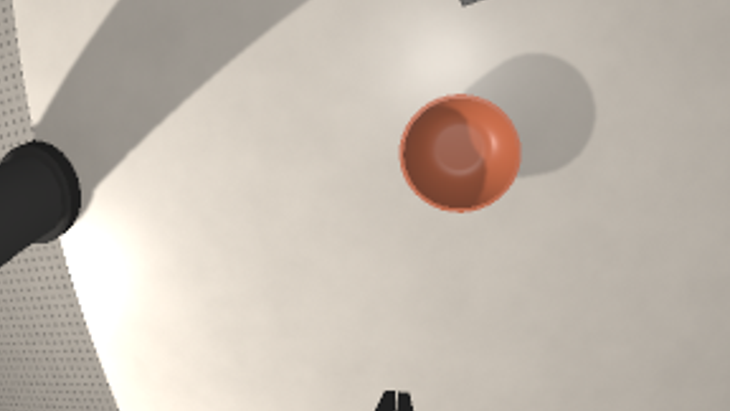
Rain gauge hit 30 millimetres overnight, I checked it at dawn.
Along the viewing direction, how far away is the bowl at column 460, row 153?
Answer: 428 millimetres.
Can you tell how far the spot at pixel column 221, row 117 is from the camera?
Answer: 445 millimetres.
